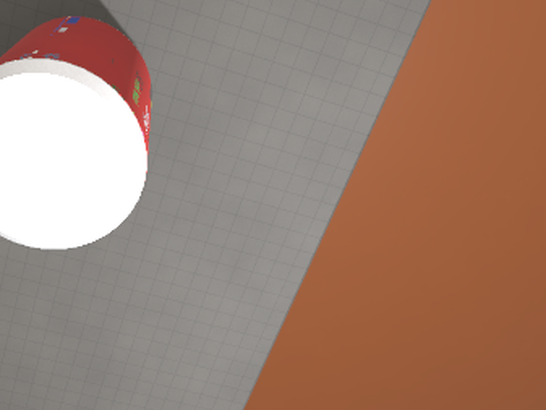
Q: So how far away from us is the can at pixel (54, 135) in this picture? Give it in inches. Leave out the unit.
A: 8.5
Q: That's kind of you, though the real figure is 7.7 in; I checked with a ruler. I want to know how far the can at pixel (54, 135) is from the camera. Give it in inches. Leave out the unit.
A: 7.7
